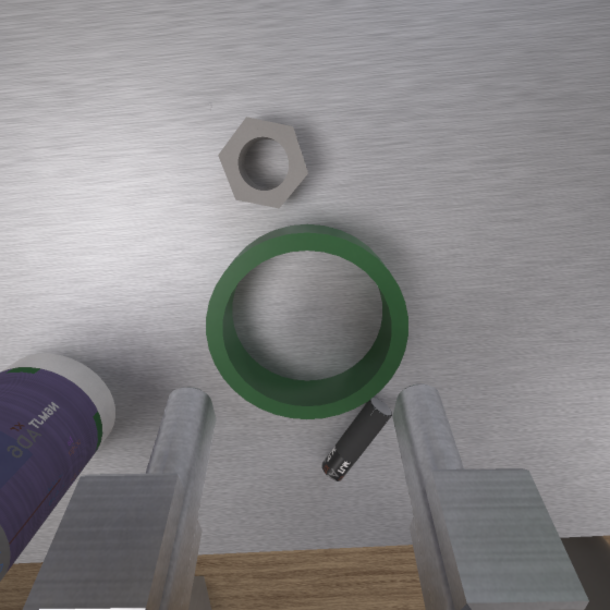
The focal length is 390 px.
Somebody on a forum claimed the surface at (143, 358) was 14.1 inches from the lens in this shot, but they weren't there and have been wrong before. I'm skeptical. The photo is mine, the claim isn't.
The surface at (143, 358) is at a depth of 8.2 inches.
